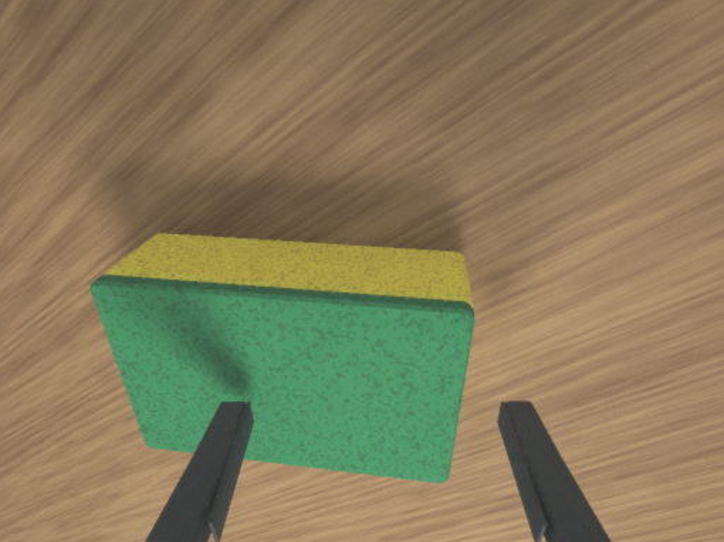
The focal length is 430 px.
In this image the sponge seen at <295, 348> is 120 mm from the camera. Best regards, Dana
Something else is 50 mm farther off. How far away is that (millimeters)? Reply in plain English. Going by the figure you gave, it's 170 mm.
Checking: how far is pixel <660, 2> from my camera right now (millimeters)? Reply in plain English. Depth: 100 mm.
